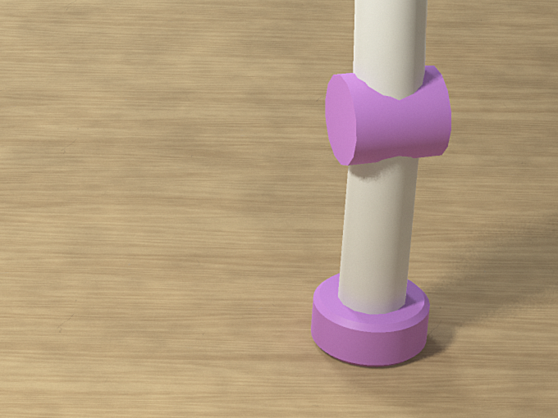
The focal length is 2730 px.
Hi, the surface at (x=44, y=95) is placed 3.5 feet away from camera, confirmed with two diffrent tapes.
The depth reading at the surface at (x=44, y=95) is 3.5 feet.
